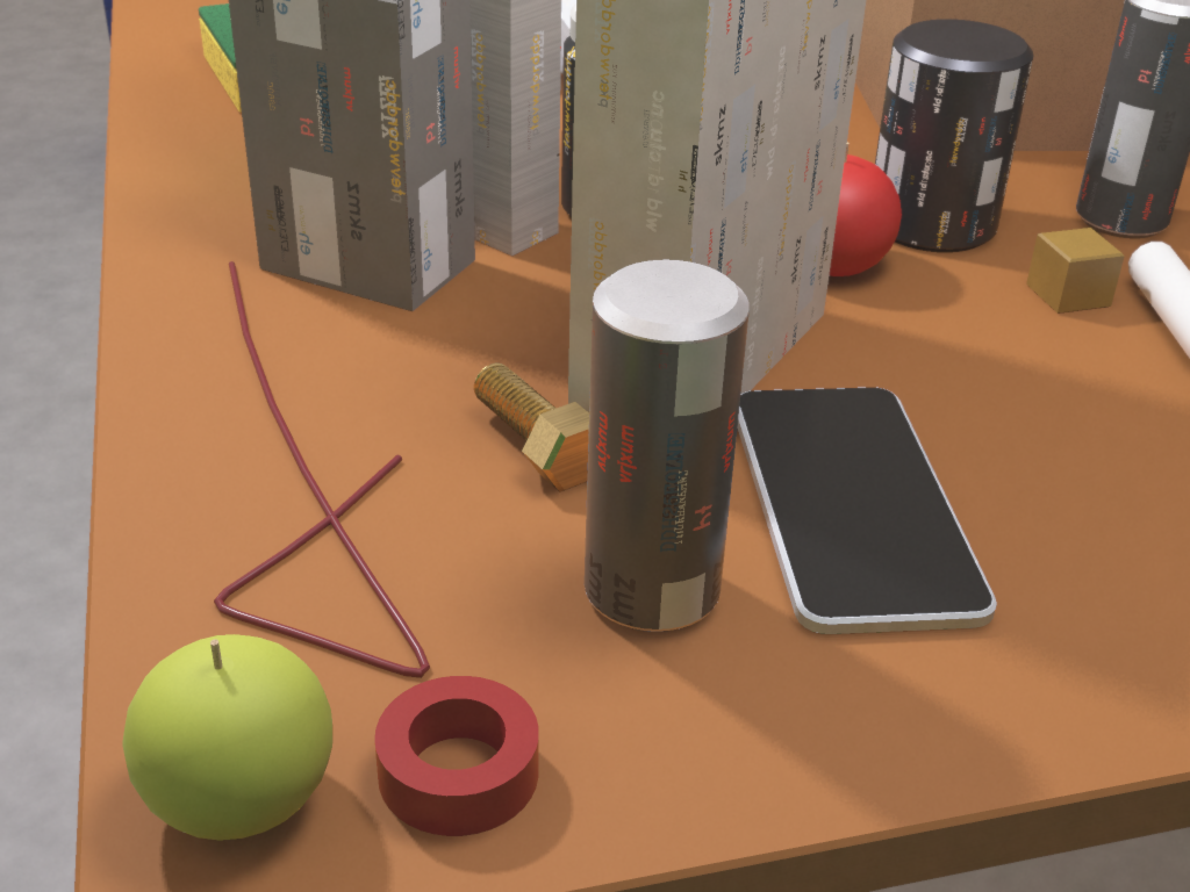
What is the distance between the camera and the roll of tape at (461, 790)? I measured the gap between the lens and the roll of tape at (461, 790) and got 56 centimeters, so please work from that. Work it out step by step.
Distance = 56.0 cm (from the question)
There's nothing to calculate: the depth is 56.0 cm.
